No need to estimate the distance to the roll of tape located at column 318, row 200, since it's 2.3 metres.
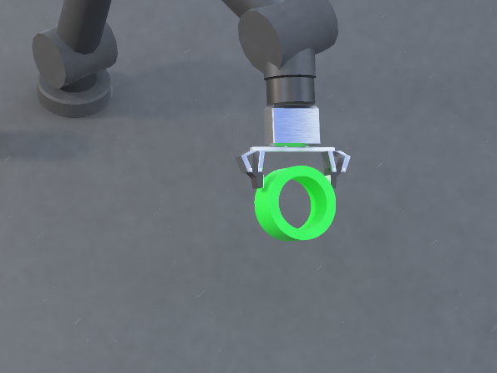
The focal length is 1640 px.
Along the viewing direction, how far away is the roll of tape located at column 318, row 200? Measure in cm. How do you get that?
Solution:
Distance = 230.0 cm, as given
Answer: 230.0 cm
